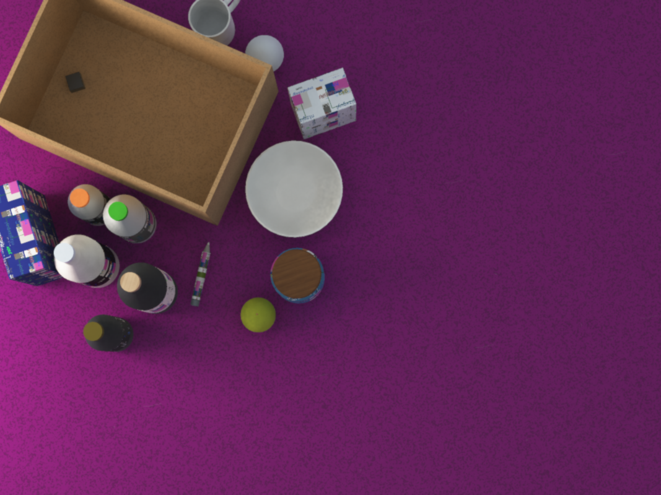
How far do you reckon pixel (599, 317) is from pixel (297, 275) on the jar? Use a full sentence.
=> A straight line from pixel (297, 275) on the jar to pixel (599, 317) would be 0.54 meters long.
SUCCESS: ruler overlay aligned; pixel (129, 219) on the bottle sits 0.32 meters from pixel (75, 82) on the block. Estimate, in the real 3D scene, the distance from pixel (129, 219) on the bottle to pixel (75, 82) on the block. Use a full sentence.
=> From pixel (129, 219) on the bottle to pixel (75, 82) on the block it is 0.32 meters.
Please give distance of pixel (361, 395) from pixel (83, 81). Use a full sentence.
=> Between pixel (361, 395) and pixel (83, 81), the distance is 0.72 meters.
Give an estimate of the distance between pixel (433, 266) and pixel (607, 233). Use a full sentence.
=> Between pixel (433, 266) and pixel (607, 233), the distance is 0.31 meters.
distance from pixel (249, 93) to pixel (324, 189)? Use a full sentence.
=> In the real scene, pixel (249, 93) and pixel (324, 189) are separated by 0.21 meters, point to point.
